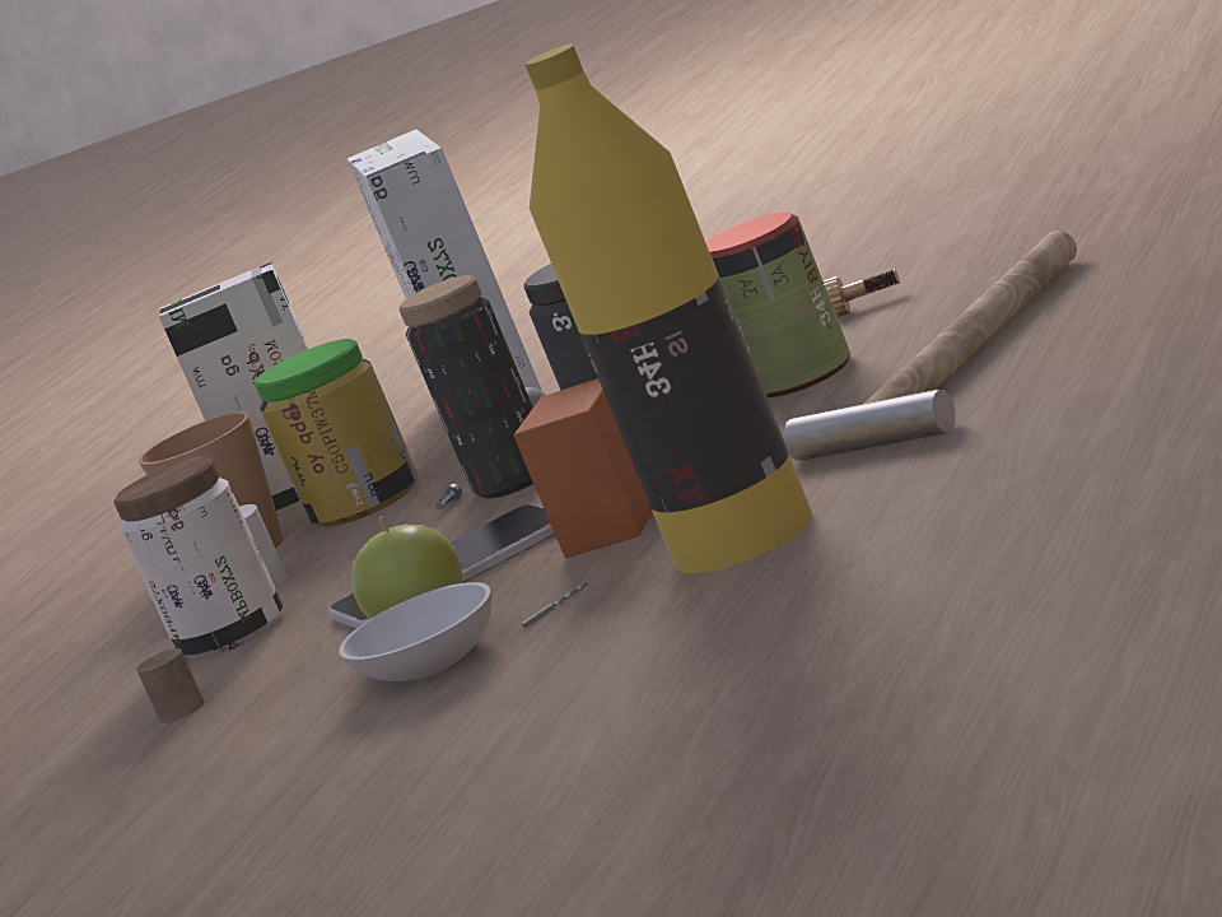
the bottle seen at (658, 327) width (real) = 0.09 m
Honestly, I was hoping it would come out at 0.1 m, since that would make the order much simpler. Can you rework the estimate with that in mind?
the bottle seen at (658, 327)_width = 0.09 m
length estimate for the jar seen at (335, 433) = 0.13 m
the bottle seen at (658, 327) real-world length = 0.32 m
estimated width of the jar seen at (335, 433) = 0.09 m
